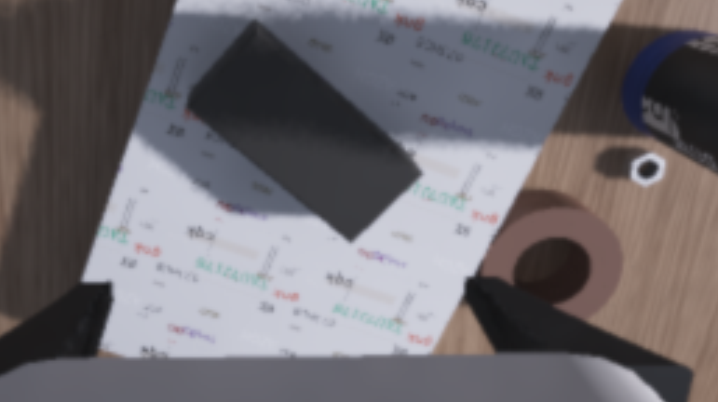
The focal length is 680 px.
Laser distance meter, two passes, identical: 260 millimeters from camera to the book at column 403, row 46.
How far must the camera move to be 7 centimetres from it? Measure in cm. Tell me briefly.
It works out to 19 centimetres.
